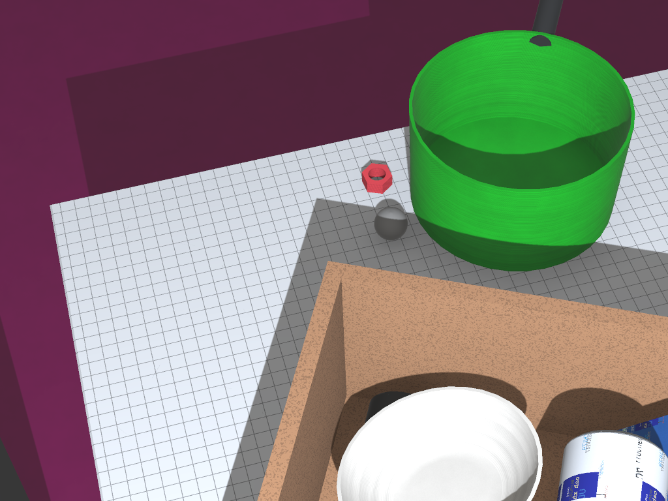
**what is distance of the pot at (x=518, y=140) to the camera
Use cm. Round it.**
128 centimetres

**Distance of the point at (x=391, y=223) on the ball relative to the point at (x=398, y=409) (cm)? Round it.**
24 centimetres

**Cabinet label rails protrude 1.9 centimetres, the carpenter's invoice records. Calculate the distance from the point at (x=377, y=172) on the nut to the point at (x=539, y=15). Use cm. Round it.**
21 centimetres

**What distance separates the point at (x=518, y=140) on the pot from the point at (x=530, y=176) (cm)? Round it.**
5 centimetres

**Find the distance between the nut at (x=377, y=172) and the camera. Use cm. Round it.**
126 centimetres

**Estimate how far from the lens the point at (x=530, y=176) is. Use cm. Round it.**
125 centimetres

